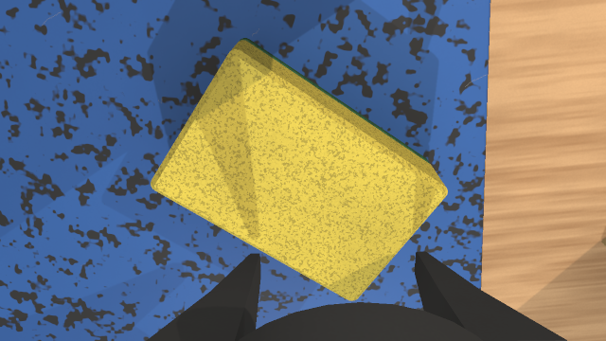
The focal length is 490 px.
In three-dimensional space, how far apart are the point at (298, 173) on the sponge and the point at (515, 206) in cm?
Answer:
10.7 centimeters or so.
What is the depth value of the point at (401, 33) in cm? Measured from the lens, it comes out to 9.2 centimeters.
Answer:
Based on your figure, 9.2 centimeters.
